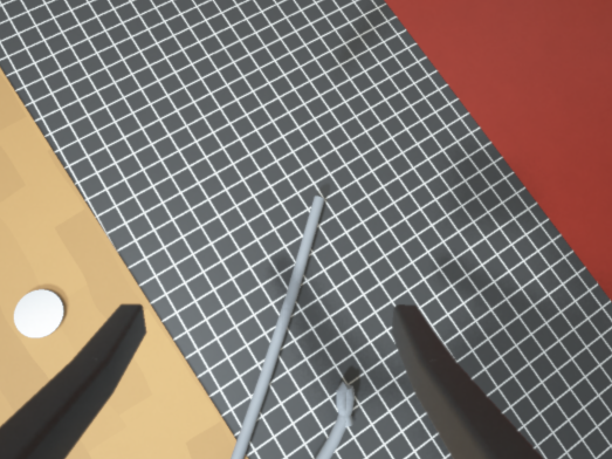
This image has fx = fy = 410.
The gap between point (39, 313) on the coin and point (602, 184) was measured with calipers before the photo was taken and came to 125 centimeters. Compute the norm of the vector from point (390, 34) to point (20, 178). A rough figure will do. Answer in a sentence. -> Measured point to point, point (390, 34) and point (20, 178) are 21 centimeters apart.
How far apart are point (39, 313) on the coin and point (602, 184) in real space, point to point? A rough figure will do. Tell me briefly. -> Straight-line distance, point (39, 313) on the coin to point (602, 184): 125 centimeters.
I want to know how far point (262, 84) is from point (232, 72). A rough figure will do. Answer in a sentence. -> A string stretched from point (262, 84) to point (232, 72) would measure 2 centimeters.
